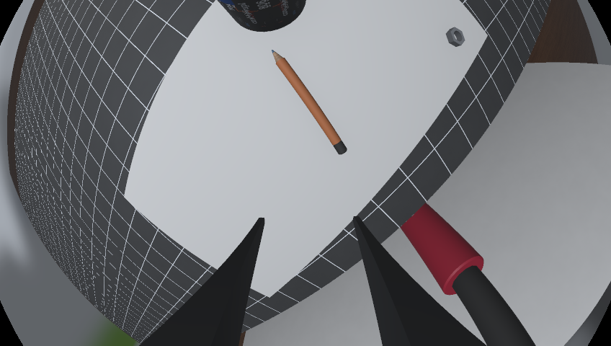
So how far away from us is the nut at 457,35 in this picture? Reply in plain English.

149 mm or so.

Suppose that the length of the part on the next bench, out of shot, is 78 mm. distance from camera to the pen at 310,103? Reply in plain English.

Around 173 mm.

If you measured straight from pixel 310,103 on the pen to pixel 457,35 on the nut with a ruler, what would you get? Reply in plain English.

They're about 192 mm apart.

